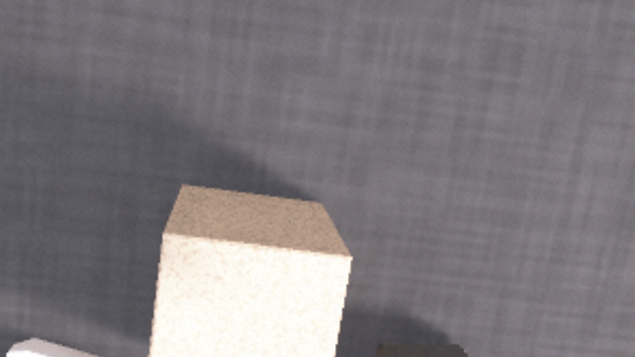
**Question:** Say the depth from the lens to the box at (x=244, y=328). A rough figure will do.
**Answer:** 7 inches

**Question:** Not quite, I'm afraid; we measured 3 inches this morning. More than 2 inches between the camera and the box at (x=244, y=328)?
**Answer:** yes

